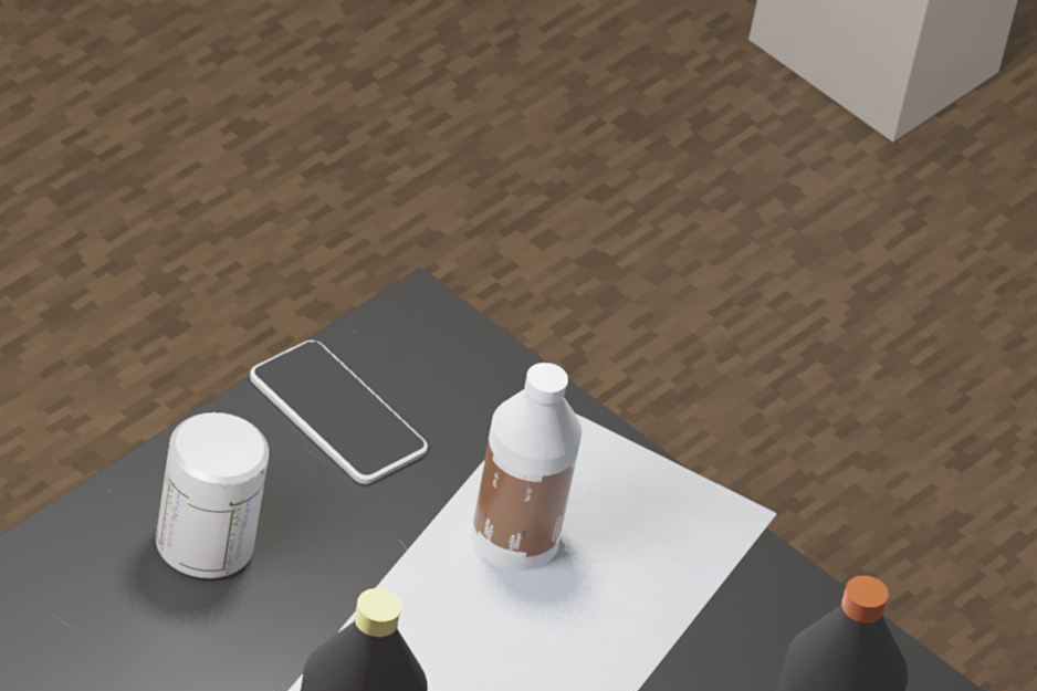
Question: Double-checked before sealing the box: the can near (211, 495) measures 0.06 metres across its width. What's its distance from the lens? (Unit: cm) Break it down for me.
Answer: True span = 6.0 cm (as stated)
Edges: (163, 488), (260, 503)
Apparent span = √((260 - 163)² + (503 - 488)²) = 98 px
Focal length ≈ 6180 px
Distance = focal length × true span / apparent span = 6180 × 6.0 / 98 = 378.4 cm
